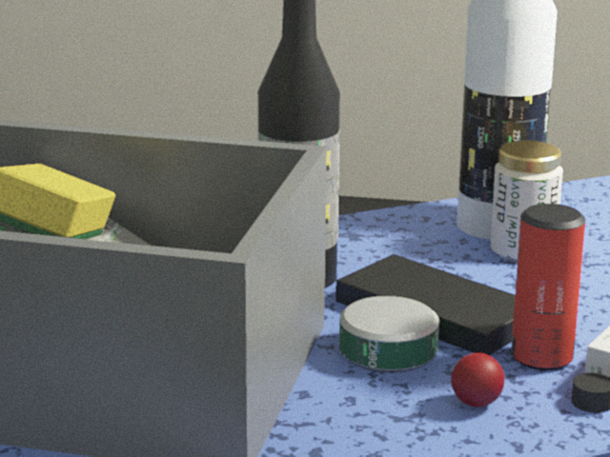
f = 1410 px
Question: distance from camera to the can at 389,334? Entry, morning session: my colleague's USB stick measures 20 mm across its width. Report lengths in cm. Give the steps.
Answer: Physical size ≈ 8.3 cm
Edges: (339, 334), (437, 334)
Apparent size = 437 - 339 = 98 px
Depth = focal length × physical size / apparent size = 1410 × 8.3 / 98 = 119.4 cm
